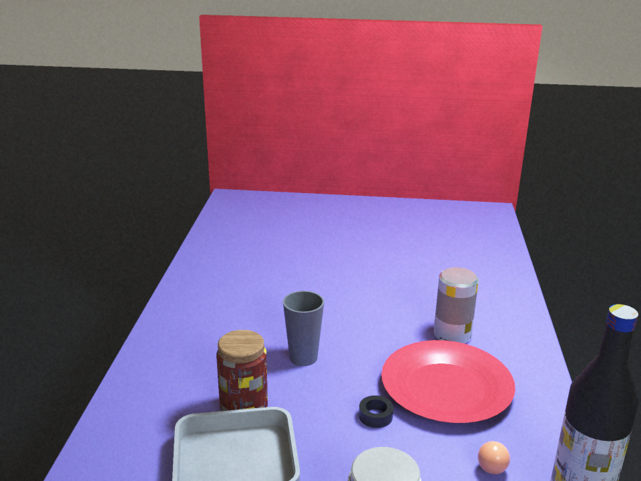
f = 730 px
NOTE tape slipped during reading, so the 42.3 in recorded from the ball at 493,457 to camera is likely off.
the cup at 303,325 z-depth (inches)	45.4
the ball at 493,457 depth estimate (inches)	38
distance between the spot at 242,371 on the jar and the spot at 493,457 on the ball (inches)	14.2
